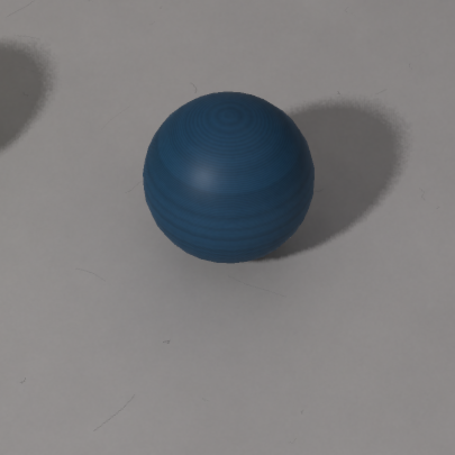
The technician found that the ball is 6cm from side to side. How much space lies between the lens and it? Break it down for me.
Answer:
Physical size = 6.0 cm, as given
Opposite edges: (143, 176), (314, 176)
Size in the image = 314 − 143 = 171 px
Focal length ≈ 1220 px
Depth = focal length × physical size ÷ size in the image = 1220 × 6.0 ÷ 171 = 42.8 cm
